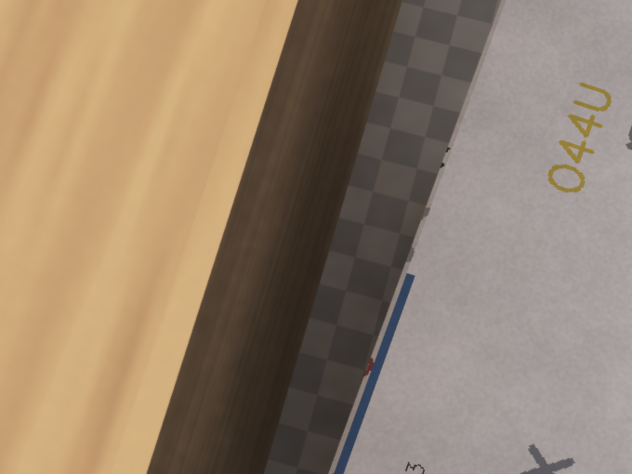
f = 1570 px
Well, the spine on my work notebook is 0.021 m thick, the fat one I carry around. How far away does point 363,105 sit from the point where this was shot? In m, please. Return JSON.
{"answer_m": 0.461}
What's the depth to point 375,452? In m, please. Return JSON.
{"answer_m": 0.249}
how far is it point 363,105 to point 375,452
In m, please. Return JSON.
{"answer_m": 0.224}
